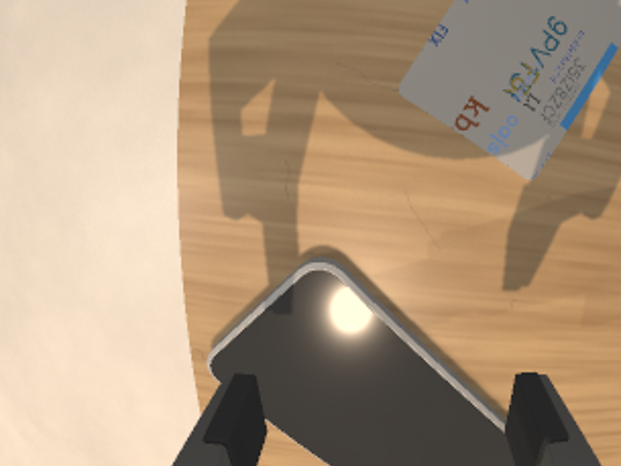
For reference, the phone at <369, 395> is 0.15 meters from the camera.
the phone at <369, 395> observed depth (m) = 0.15
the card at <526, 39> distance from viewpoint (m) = 0.11
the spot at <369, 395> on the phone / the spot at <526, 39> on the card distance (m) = 0.135
